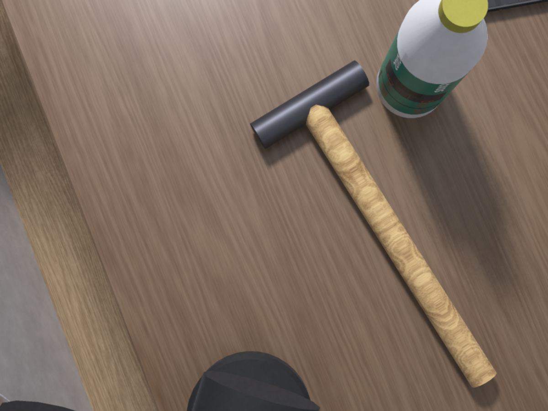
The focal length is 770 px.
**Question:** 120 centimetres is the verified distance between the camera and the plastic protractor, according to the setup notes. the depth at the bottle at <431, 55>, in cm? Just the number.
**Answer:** 54.7

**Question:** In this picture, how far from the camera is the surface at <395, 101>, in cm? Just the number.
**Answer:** 66.9

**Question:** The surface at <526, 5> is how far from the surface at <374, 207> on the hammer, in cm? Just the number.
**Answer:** 24.2

